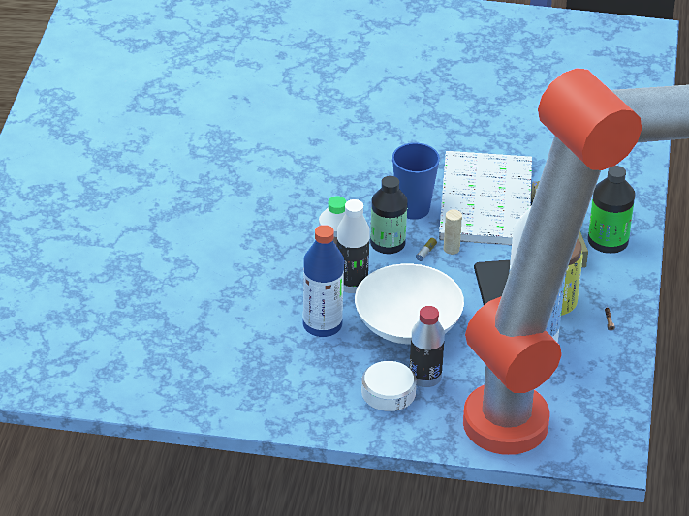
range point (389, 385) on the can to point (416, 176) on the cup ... 44 cm.
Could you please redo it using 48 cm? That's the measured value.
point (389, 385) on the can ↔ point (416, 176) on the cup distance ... 48 cm.
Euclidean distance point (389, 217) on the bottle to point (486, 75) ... 60 cm.
